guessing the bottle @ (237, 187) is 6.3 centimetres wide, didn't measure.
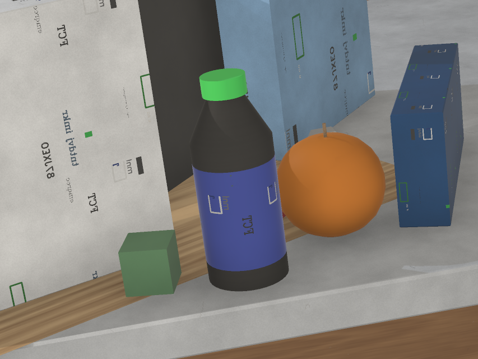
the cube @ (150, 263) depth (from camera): 78.5 centimetres
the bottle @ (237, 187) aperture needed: 5.5 centimetres
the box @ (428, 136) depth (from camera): 82.3 centimetres
